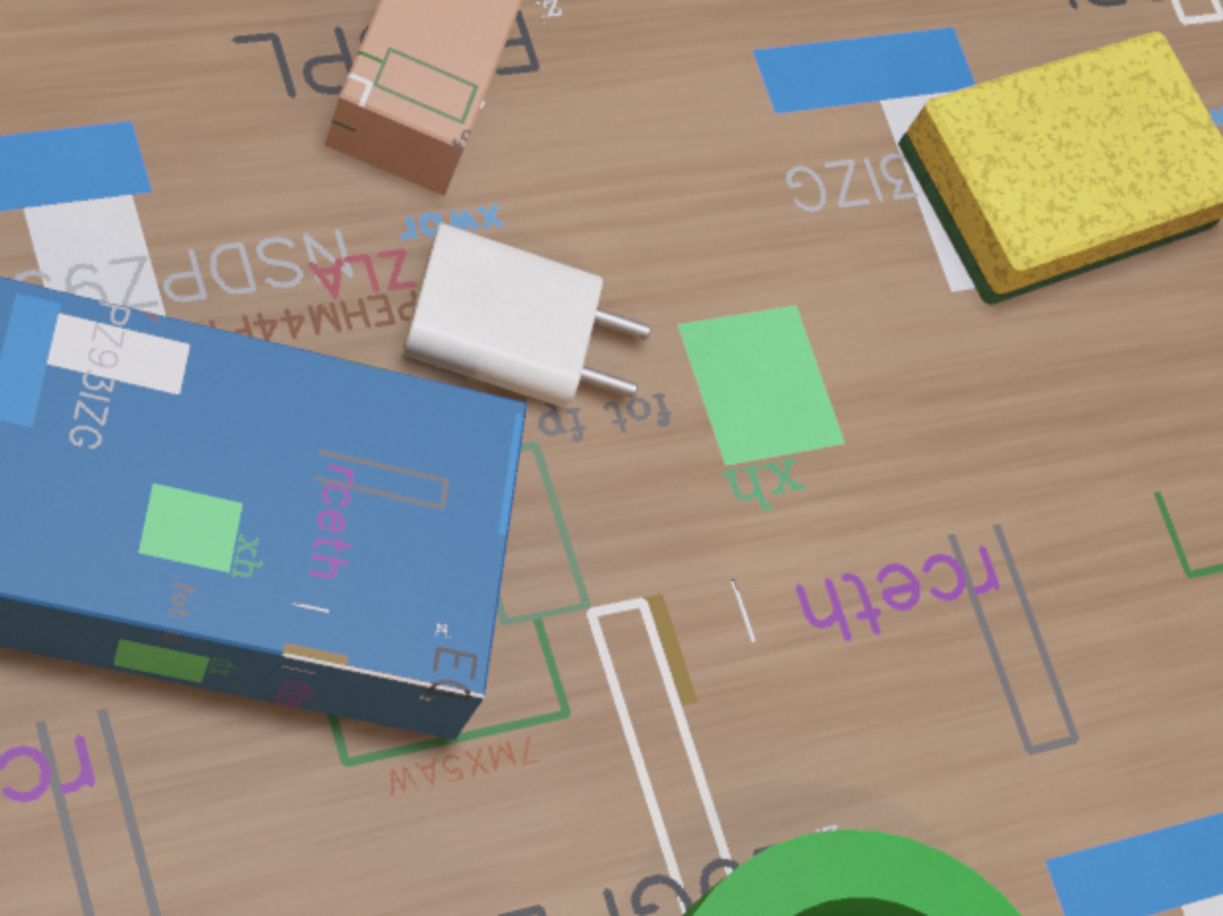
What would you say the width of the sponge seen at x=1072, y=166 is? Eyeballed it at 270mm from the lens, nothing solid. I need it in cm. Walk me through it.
Depth ≈ 69.9 cm
Opposite edges: (1039, 67), (1107, 262)
Size in the image = √((1107 − 1039)² + (262 − 67)²) = 207 px
Focal length ≈ 2330 px
Real size = depth × size in the image / focal length = 69.9 × 207 / 2330 = 6.2 cm
